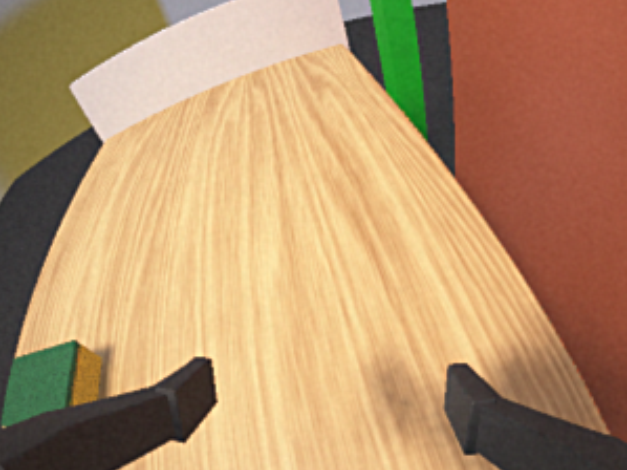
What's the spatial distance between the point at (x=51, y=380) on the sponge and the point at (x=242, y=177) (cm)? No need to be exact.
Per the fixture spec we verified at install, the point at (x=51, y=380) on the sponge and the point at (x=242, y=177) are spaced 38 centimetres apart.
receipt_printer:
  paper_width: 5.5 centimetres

38 centimetres

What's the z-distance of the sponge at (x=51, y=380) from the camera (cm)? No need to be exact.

about 30 centimetres

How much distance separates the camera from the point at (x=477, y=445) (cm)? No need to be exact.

about 10 centimetres

